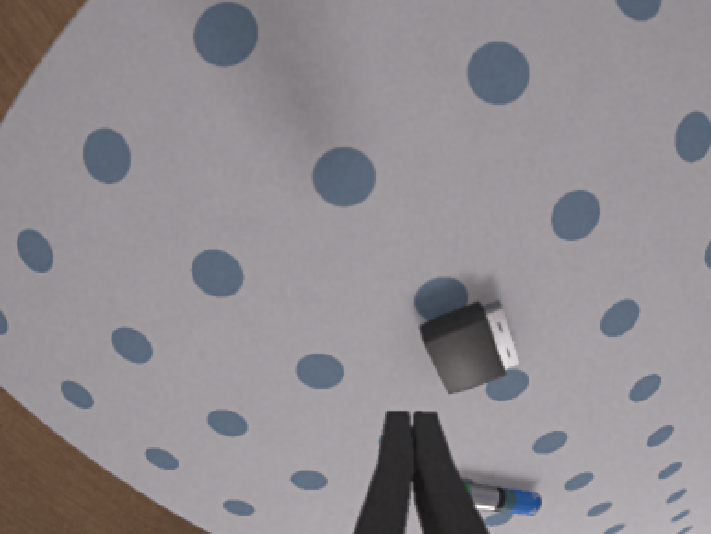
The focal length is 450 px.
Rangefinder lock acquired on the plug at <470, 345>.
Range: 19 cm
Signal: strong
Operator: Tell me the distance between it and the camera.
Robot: 19 cm.
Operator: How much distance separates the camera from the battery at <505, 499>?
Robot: 25.8 cm.
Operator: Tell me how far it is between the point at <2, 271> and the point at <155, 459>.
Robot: 15.3 cm.
